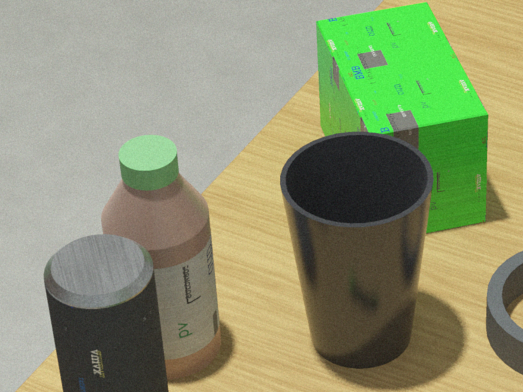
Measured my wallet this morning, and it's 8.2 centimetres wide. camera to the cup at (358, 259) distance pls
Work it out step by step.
Real size ≈ 7.0 cm
Edges: (296, 262), (425, 236)
Size in pixels = √((425 - 296)² + (262 - 236)²) = 132 px
Focal length ≈ 1940 px
Depth = focal length × real size / size in pixels = 1940 × 7.0 / 132 = 102.9 cm
